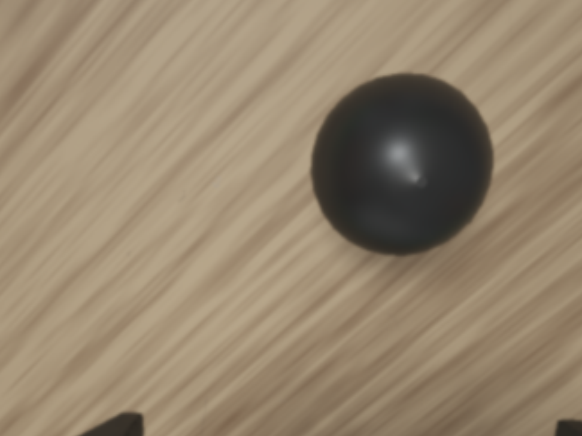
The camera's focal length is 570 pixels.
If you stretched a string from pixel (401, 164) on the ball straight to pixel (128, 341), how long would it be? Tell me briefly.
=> 15.8 centimeters
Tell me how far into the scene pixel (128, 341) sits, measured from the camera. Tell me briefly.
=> Looks like 26.7 centimeters.
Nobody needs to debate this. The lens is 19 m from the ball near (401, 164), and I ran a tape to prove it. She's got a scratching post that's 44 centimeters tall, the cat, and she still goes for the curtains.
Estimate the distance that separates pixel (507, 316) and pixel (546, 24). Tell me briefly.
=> Around 12.7 centimeters, point to point.
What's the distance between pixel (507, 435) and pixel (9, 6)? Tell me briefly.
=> roughly 30.1 centimeters
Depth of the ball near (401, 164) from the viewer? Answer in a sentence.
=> That 19 m doesn't fit this picture. I'd estimate 18.8 centimeters.
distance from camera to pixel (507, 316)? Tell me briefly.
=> 27.2 centimeters or so.
